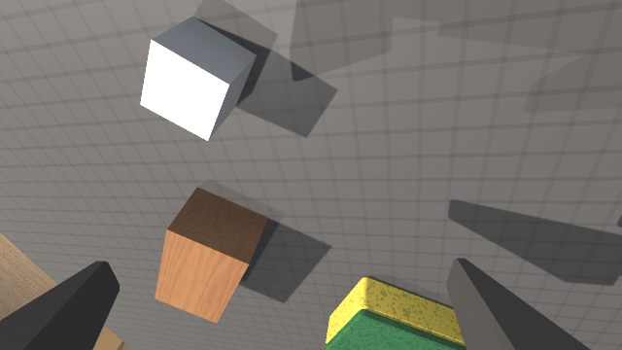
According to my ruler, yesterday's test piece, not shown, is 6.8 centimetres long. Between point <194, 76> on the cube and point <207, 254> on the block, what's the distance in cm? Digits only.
10.9
